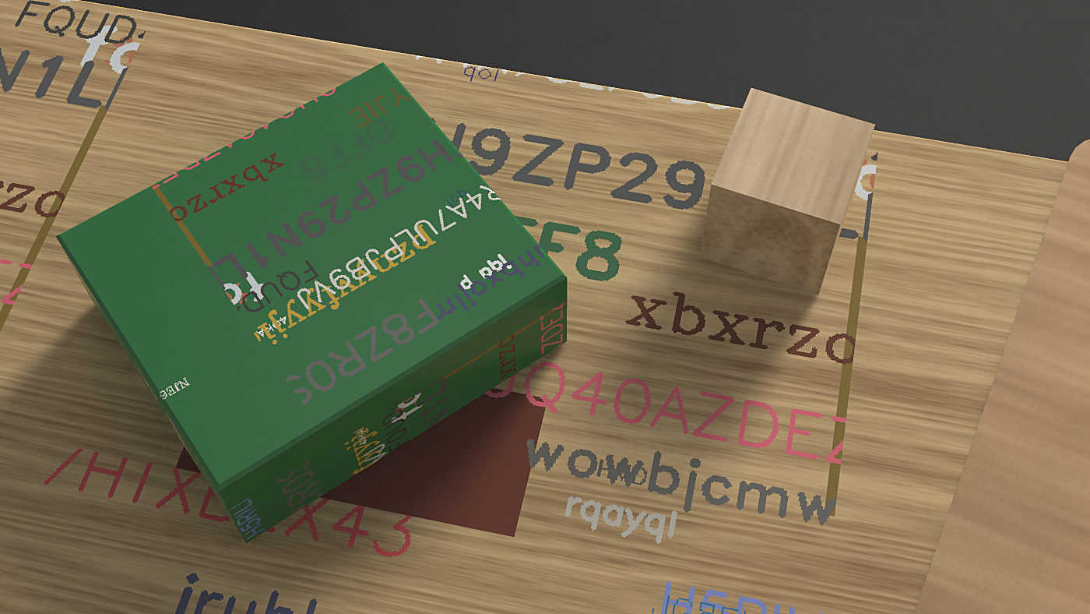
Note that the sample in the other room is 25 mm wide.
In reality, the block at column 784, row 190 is 29 mm wide.
